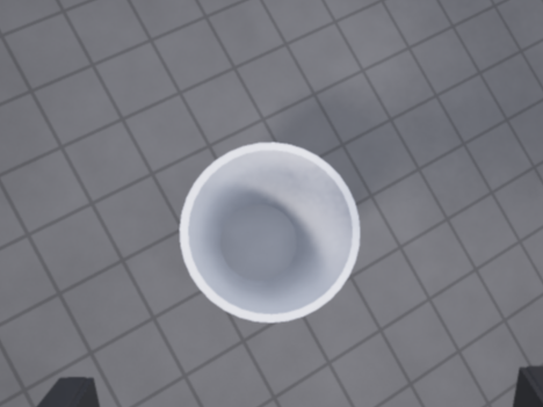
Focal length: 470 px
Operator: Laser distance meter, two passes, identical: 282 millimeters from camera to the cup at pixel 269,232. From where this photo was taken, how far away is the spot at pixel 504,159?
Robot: roughly 306 millimeters
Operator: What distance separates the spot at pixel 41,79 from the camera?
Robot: roughly 287 millimeters
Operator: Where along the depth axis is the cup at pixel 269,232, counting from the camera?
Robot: 282 millimeters
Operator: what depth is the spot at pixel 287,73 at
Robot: roughly 300 millimeters
